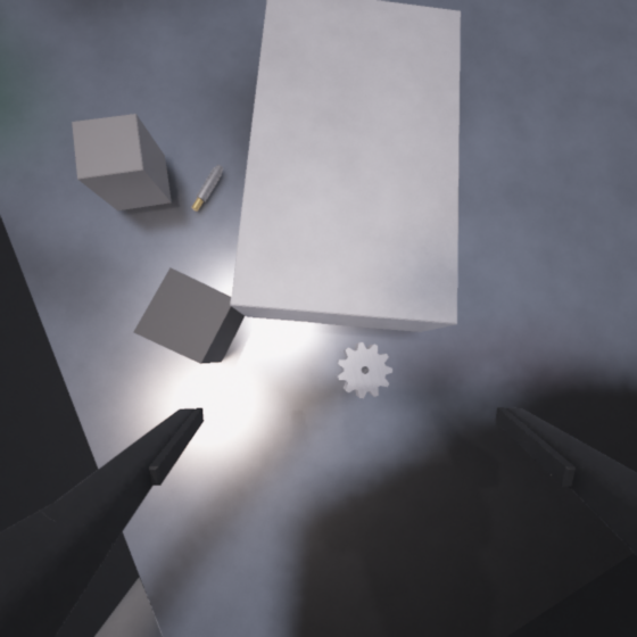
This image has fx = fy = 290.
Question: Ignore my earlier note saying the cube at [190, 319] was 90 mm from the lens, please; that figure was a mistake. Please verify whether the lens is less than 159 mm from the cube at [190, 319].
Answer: No

